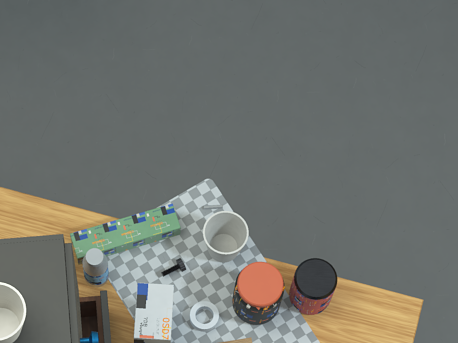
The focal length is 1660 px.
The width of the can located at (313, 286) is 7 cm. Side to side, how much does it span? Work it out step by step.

Actual span ≈ 7.0 cm (your figure)
So the width is 7.0 cm.
